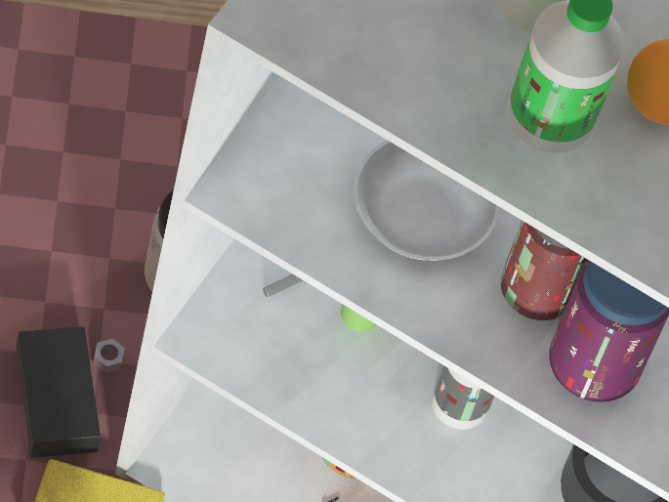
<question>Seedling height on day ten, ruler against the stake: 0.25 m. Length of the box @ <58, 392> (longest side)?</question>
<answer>0.12 m</answer>
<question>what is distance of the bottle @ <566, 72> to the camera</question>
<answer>2.47 m</answer>
